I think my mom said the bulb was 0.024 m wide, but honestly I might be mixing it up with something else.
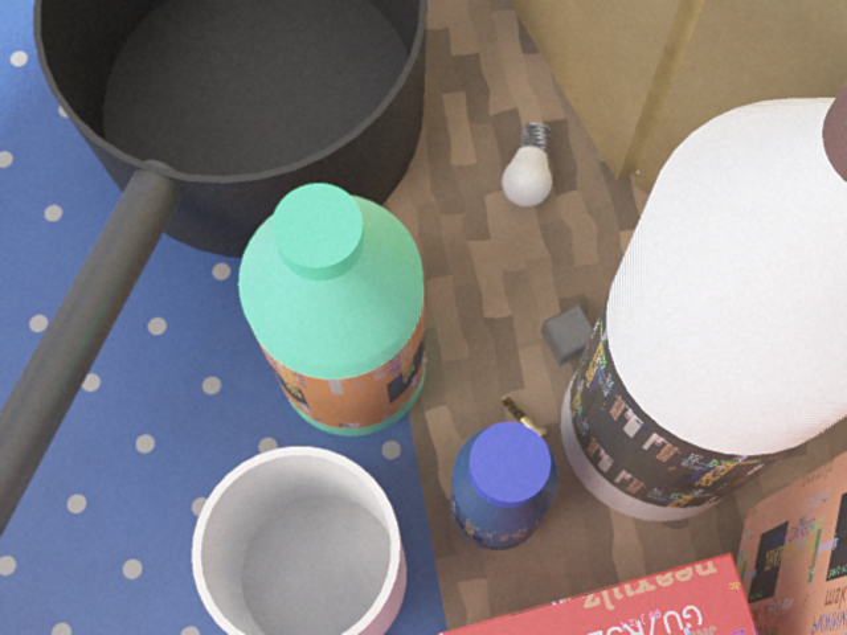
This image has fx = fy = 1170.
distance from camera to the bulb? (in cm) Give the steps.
Real size ≈ 1.8 cm
Opposite edges: (510, 164), (547, 164)
Size in the image = 547 - 510 = 37 px
Distance = focal length · real size / size in the image = 1170 · 1.8 / 37 = 56.9 cm
